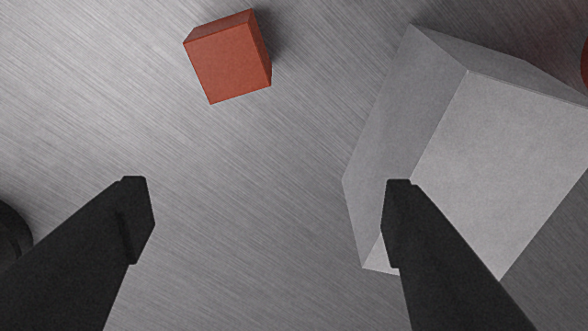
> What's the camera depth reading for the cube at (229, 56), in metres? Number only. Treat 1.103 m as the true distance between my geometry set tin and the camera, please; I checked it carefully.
0.225
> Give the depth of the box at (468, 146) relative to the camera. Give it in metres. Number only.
0.195
